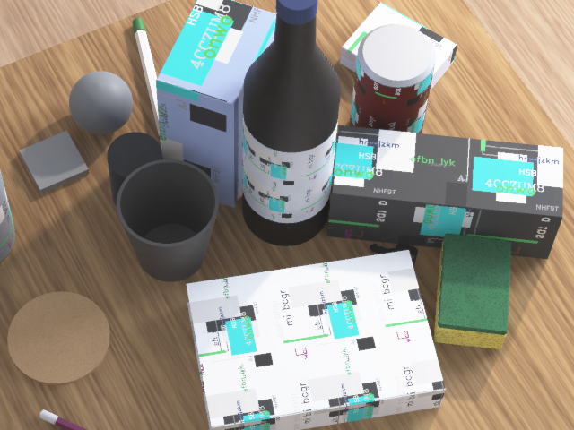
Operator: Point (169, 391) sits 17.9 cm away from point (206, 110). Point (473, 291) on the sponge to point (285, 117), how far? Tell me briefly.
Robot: It comes to 18.1 cm.
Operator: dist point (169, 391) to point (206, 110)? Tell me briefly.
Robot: 17.9 cm, going by the figure you gave.
